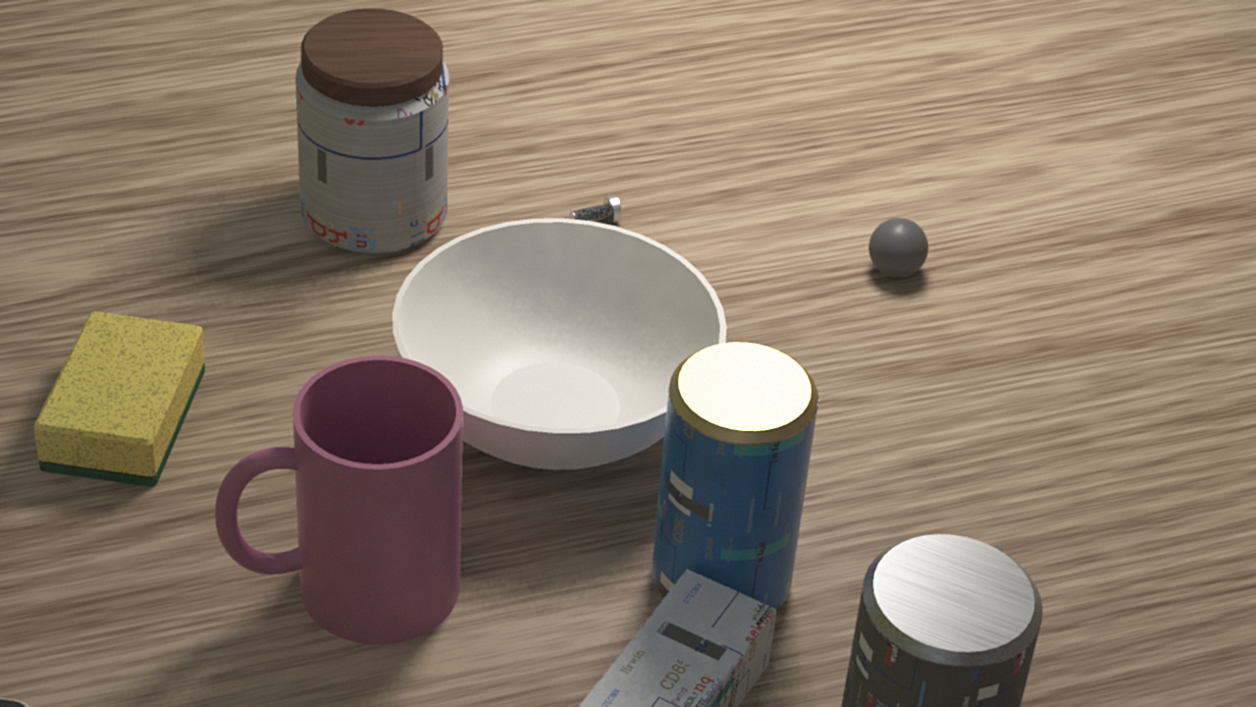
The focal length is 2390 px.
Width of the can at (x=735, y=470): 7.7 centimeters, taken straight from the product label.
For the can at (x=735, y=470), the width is 7.7 centimeters.
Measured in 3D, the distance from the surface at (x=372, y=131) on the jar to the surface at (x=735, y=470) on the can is 37.9 centimeters.
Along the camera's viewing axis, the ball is 153.9 centimeters out.
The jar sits 148 centimeters from the camera.
